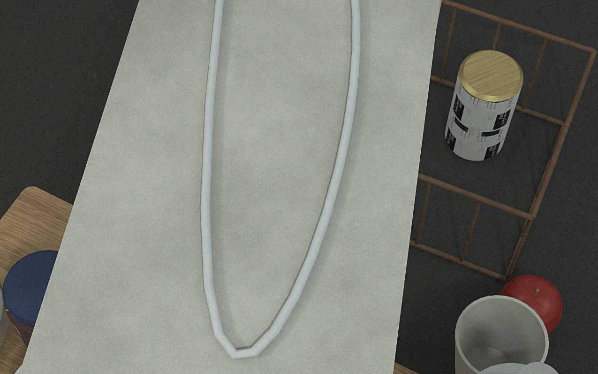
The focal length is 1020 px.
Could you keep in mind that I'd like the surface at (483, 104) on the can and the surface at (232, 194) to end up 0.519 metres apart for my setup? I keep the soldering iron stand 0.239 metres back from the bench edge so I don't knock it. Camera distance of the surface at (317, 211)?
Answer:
around 0.465 metres
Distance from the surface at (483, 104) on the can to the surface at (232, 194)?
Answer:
around 0.612 metres
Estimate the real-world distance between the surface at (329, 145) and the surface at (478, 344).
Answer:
around 0.58 metres
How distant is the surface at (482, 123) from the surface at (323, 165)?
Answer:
around 0.614 metres
